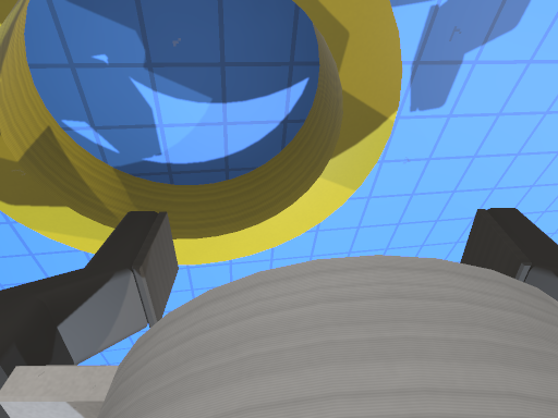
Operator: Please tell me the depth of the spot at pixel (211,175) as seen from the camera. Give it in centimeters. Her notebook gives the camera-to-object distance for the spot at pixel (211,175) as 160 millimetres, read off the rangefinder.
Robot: 16 centimeters from the camera.
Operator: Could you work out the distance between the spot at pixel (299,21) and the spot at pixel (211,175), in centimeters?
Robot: 7.1 centimeters
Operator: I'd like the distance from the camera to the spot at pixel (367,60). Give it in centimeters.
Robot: The camera is 10 centimeters from the spot at pixel (367,60).
